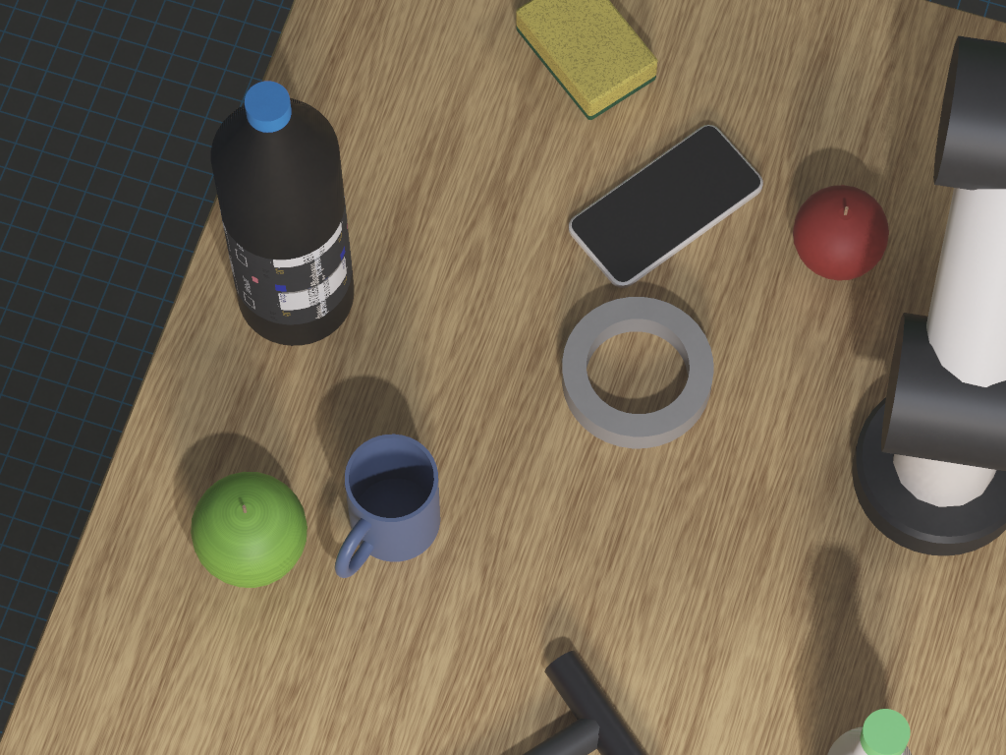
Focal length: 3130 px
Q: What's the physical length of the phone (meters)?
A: 0.14
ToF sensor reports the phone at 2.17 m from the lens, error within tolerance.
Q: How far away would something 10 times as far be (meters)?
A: 21.7
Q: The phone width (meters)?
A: 0.06
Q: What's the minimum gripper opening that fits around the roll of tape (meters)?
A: 0.1
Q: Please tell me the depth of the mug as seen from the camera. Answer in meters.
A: 2.09
